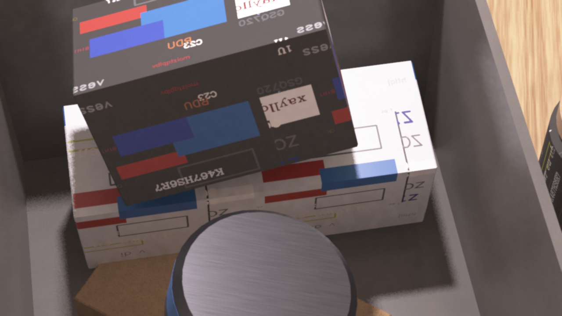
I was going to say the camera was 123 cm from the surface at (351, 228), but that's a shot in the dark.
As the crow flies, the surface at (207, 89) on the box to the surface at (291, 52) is 4 cm.
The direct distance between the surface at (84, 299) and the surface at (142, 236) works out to 5 cm.
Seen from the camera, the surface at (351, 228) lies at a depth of 78 cm.
